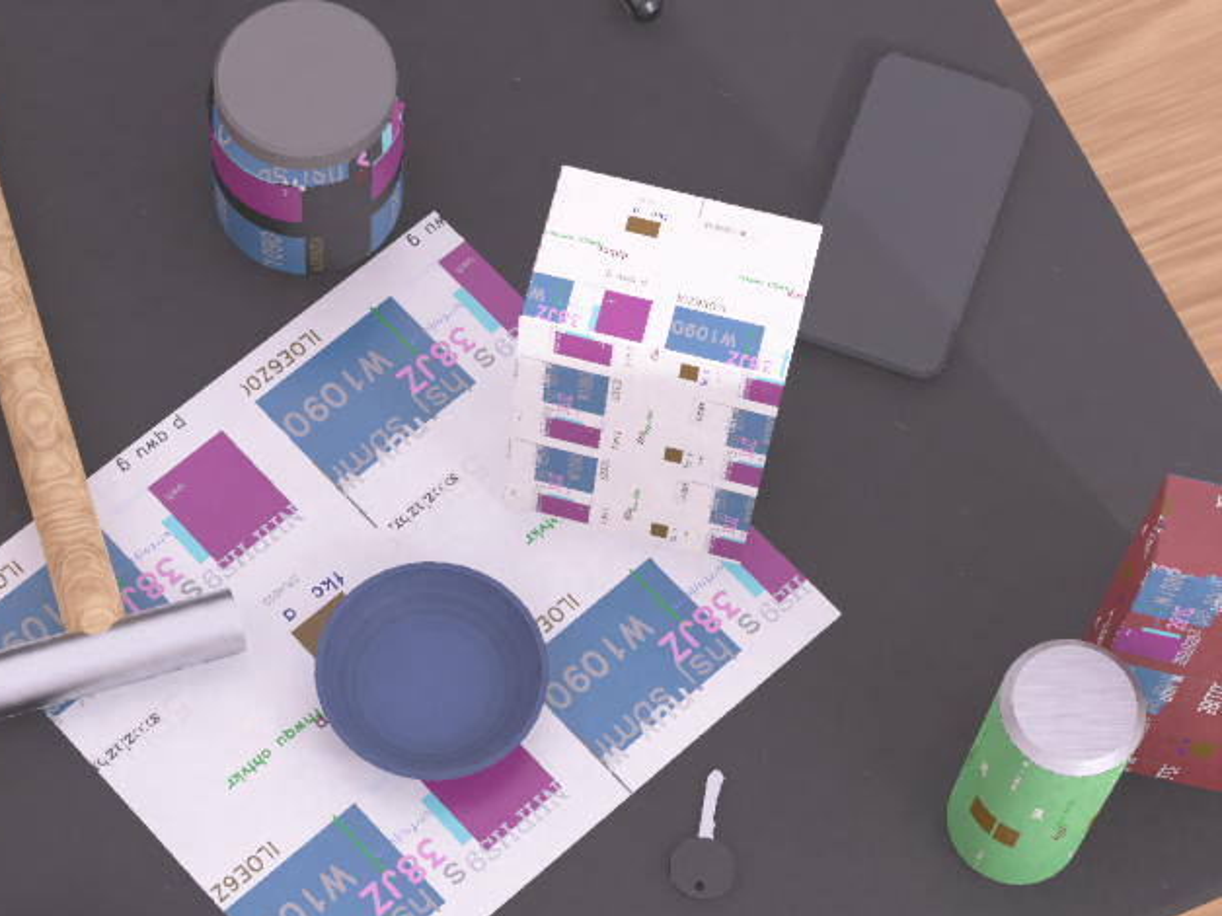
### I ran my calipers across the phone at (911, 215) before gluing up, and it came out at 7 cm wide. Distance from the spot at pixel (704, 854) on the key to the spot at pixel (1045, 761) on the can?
It comes to 17 cm.

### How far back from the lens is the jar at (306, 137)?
137 cm.

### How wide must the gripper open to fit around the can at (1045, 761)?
5 cm

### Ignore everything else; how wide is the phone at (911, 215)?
You said it's 7 cm.

